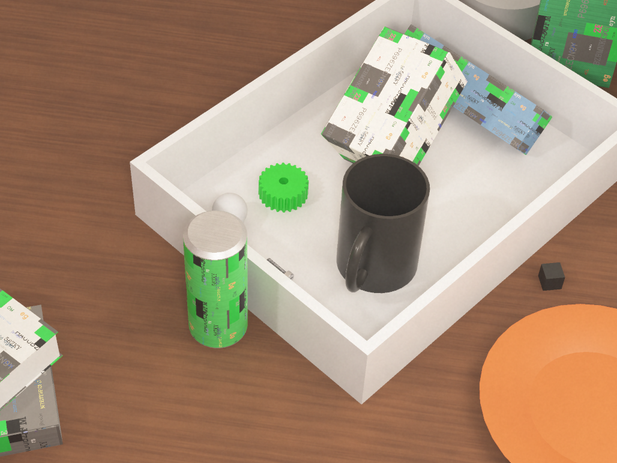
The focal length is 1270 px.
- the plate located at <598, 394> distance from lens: 110.8 centimeters.
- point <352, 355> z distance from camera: 105.9 centimeters.
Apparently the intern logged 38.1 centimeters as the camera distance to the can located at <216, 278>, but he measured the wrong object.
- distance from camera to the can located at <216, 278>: 104.7 centimeters.
